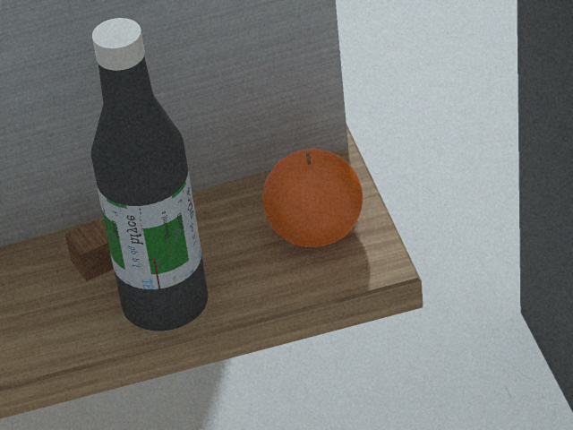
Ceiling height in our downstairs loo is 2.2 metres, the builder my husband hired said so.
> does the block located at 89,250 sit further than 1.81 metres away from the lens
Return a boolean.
false
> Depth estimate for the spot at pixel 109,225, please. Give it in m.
1.32 metres
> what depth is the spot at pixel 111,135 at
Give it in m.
1.27 metres
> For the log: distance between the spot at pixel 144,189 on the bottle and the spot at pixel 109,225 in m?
0.05 metres
